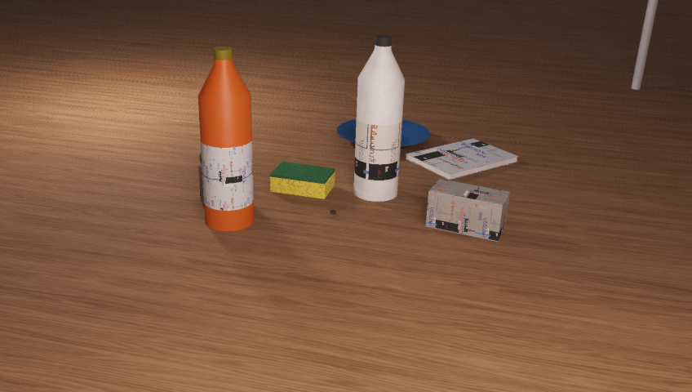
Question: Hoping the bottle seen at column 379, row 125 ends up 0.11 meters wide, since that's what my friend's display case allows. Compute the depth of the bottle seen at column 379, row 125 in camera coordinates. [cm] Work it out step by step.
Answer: True size ~ 8.4 cm
Opposite edges: (357, 117), (402, 119)
Size in pixels = sqrt((402 - 357)**2 + (119 - 117)**2) = 45 px
Focal length ~ 700 px
Distance = focal length * true size / size in pixels = 700 * 8.4 / 45 = 130.7 cm
